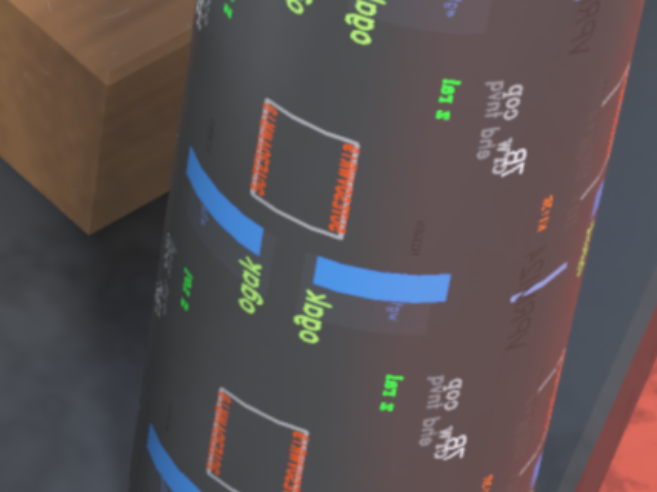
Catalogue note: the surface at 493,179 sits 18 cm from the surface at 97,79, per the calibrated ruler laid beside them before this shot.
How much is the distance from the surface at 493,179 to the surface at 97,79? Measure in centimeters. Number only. 18
